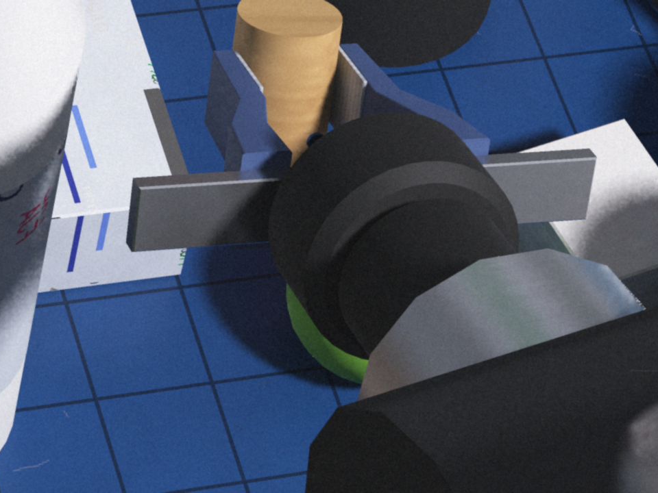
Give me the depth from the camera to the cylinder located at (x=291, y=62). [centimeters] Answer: approximately 97.6 cm
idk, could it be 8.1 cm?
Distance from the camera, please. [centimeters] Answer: approximately 97.6 cm
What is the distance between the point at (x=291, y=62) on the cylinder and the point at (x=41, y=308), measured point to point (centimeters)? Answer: approximately 24.4 cm
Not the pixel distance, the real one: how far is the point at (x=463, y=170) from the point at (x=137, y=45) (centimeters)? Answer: approximately 33 cm
